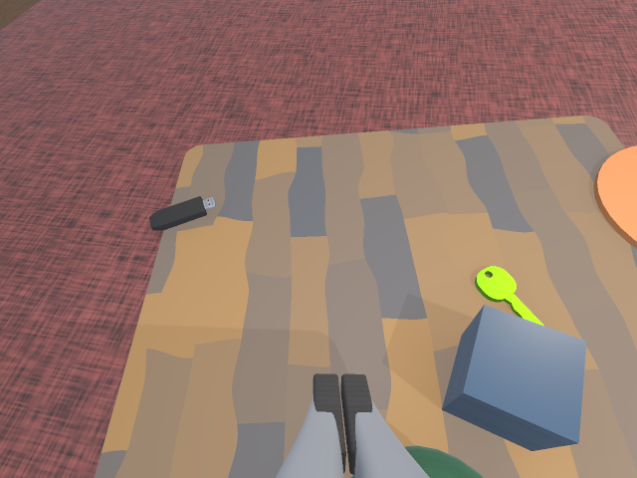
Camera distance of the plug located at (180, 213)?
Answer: 22.5 centimeters
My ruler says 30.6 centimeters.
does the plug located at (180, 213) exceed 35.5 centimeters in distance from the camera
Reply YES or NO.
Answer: NO
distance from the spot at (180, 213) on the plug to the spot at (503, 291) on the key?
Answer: 26.1 centimeters
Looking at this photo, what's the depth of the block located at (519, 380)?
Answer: 17.2 centimeters
